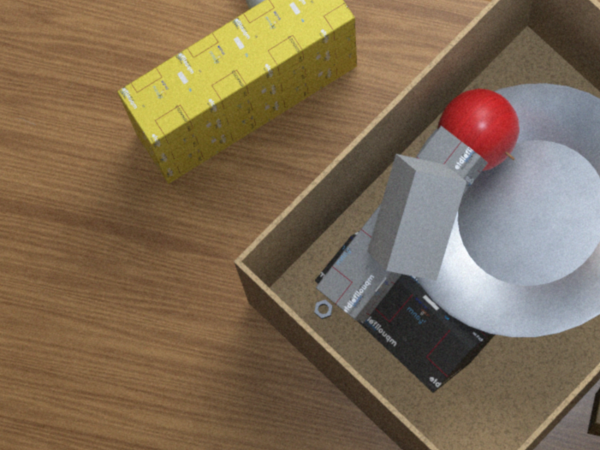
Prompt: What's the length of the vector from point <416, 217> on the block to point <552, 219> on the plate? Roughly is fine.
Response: 0.2 metres

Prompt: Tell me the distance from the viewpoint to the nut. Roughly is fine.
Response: 2.2 metres

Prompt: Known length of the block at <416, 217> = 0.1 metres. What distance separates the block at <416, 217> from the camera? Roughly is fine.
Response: 1.9 metres

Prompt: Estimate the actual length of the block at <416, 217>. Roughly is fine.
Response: 0.1 metres

